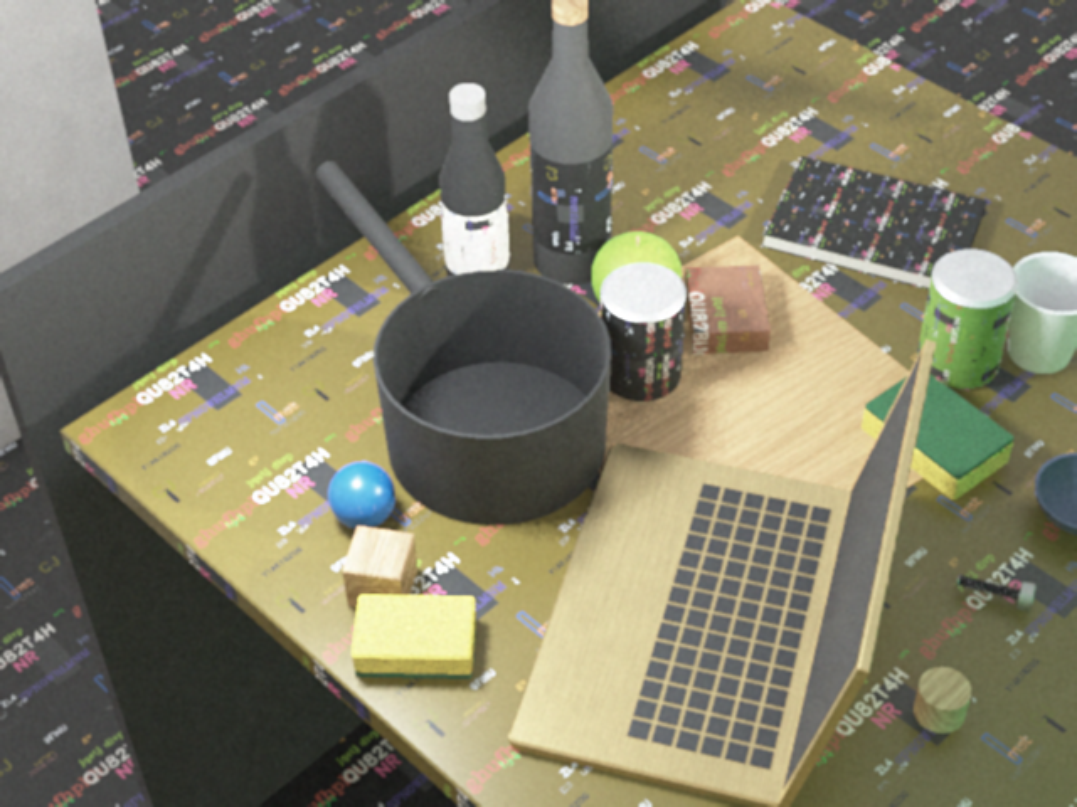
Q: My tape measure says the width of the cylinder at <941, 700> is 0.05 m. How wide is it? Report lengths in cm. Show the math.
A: Real size = 5.0 cm (from the question)
So the width is 5.0 cm.
